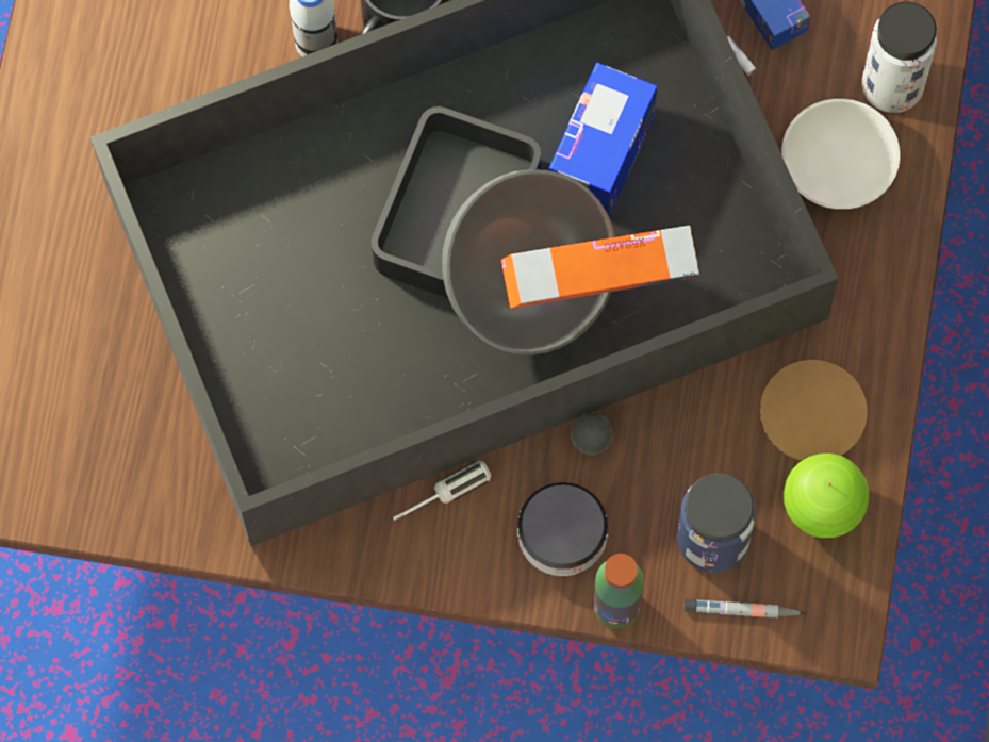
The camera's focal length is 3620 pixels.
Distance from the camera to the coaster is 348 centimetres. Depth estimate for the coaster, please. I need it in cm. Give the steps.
Distance from the camera ≈ 348.0 cm, as given
So the depth is 348.0 cm.
